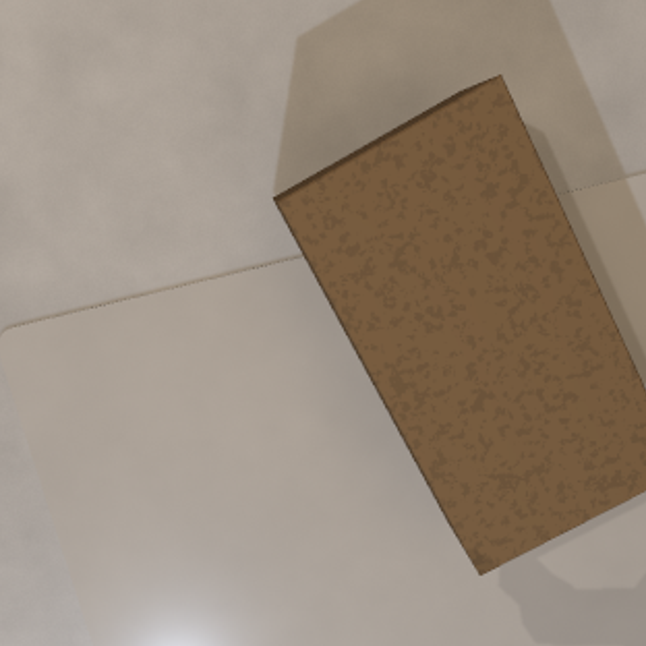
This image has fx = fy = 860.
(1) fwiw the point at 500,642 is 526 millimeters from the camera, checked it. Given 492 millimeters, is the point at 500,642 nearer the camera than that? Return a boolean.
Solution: false
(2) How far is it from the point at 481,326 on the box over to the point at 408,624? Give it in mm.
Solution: 211
